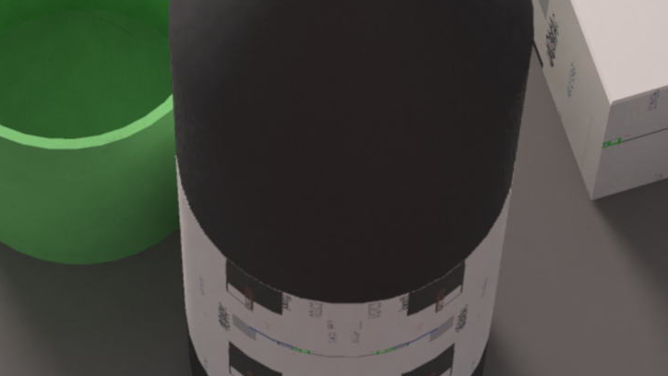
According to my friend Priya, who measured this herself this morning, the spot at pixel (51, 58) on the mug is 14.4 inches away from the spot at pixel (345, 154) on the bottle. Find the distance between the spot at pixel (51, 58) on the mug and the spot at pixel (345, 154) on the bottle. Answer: Straight line: 14.4 inches.
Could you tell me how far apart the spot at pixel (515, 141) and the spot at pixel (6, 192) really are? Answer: It comes to 10.4 inches.
